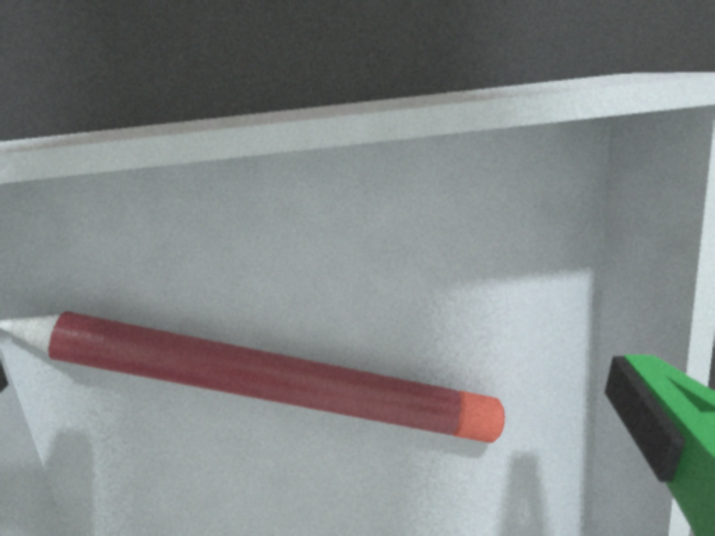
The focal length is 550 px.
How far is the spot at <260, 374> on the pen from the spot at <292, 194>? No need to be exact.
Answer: I'd say 4 cm.
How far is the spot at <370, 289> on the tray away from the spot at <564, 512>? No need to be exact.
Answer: About 8 cm apart.
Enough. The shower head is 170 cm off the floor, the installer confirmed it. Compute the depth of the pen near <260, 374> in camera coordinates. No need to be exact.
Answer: About 11 cm from the camera.
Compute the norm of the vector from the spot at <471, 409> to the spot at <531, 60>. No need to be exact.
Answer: 7 cm or so.
